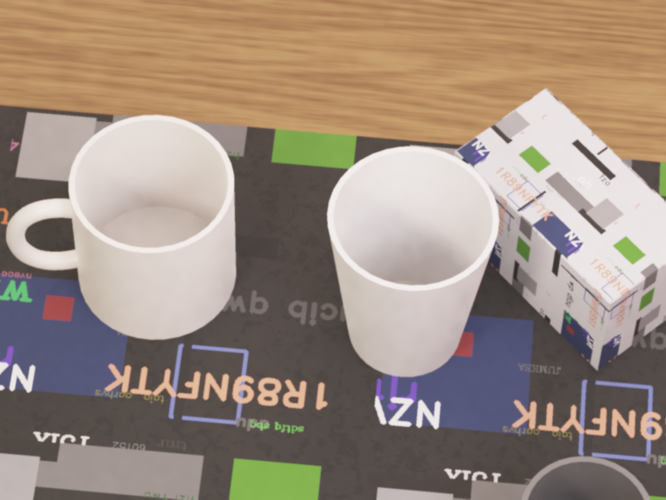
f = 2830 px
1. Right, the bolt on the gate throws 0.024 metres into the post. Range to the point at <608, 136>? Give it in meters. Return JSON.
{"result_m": 2.72}
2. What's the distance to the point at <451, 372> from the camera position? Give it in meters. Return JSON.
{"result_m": 1.56}
